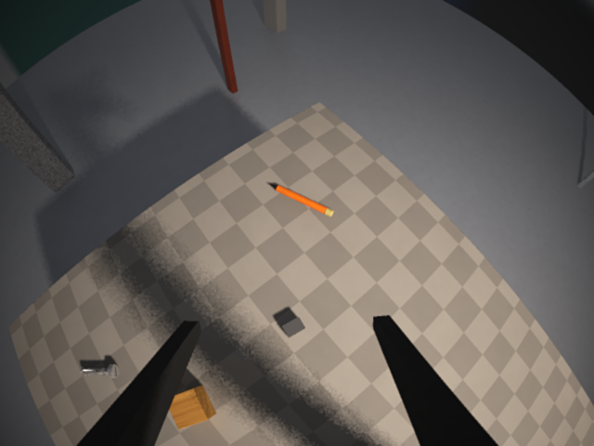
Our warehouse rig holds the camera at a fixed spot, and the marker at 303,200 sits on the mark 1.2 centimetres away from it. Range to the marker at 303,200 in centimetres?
It looks closer to 48.1 centimetres, so I'd double-check that 1.2 centimetres.
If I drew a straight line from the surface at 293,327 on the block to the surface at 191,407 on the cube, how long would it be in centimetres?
17.9 centimetres
